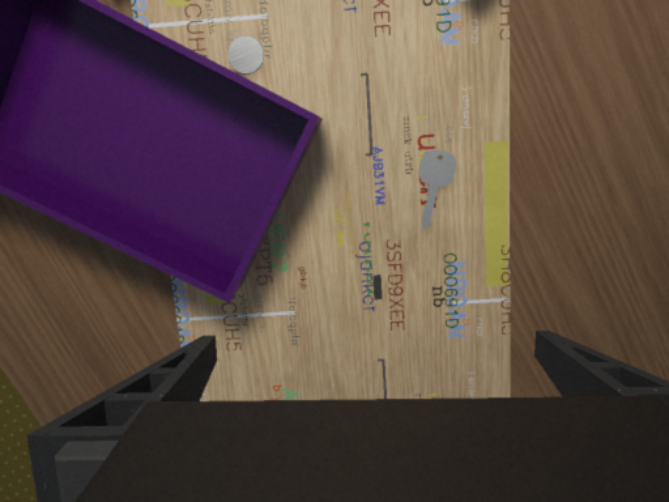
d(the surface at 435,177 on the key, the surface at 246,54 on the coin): 16 cm
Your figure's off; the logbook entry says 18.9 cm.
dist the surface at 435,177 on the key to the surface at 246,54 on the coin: 18.9 cm
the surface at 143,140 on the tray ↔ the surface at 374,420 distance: 40.7 cm
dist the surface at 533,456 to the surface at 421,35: 40 cm
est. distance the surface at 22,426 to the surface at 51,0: 145.6 cm
